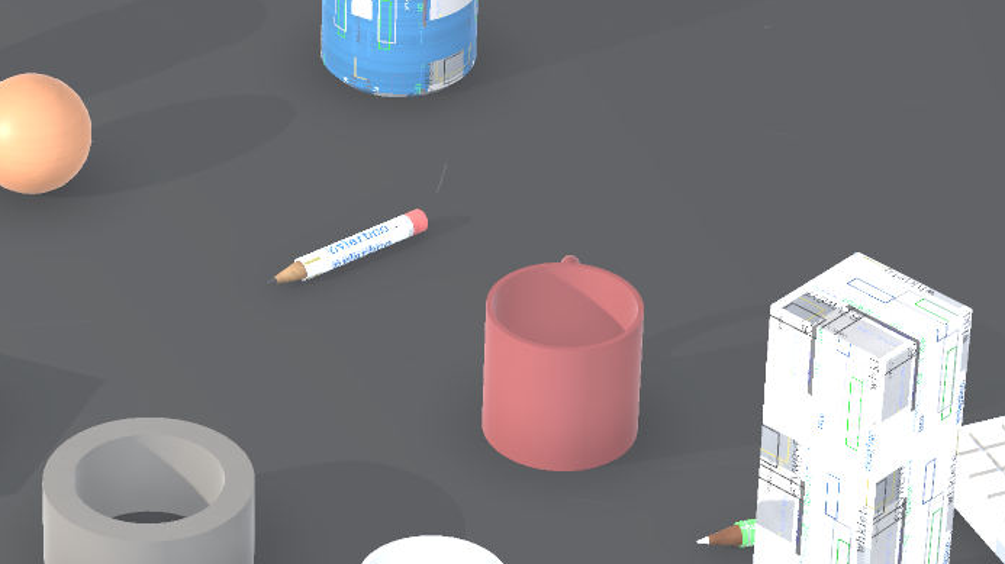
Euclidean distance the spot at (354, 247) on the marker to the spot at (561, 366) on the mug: 22 centimetres
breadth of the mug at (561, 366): 8 centimetres
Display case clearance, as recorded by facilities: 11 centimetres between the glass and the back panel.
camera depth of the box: 256 centimetres
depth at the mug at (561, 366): 274 centimetres
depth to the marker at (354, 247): 294 centimetres
